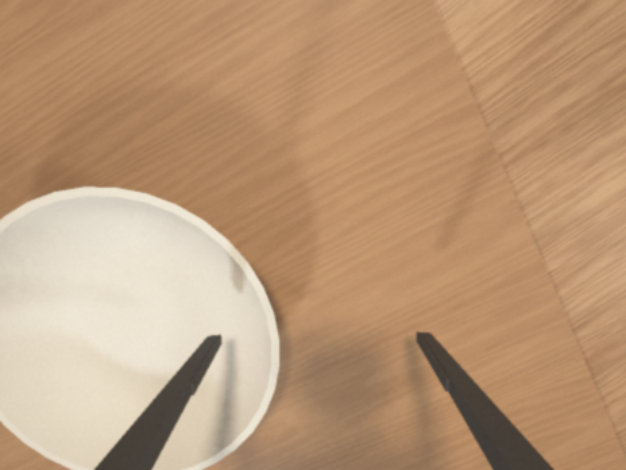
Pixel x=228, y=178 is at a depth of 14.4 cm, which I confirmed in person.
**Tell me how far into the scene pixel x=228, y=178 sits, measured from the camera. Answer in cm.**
14.4 cm

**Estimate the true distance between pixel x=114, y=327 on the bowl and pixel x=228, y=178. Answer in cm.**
approximately 8.5 cm

